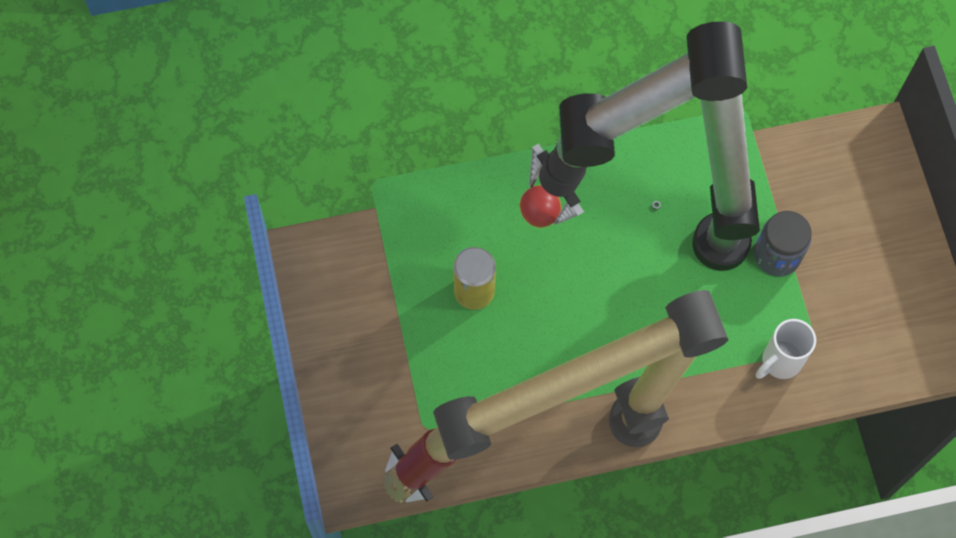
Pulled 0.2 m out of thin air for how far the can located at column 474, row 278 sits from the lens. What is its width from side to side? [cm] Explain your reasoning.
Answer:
Distance from the camera ≈ 264.4 cm
Edge pixels: (454, 278), (494, 278)
Apparent size = 494 - 454 = 40 px
Focal length ≈ 1690 px
Real size = distance from the camera × apparent size / focal length = 264.4 × 40 / 1690 = 6.3 cm
